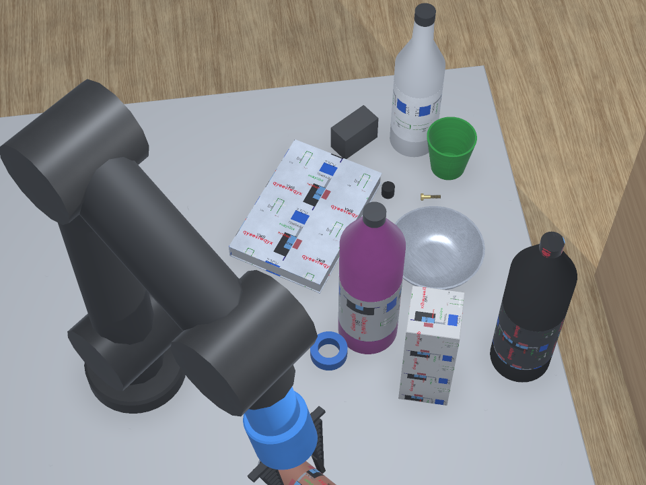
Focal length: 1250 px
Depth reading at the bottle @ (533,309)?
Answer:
Approximately 1.63 m.
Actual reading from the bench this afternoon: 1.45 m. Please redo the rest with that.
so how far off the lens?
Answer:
1.45 m.
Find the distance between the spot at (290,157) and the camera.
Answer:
Approximately 1.77 m.
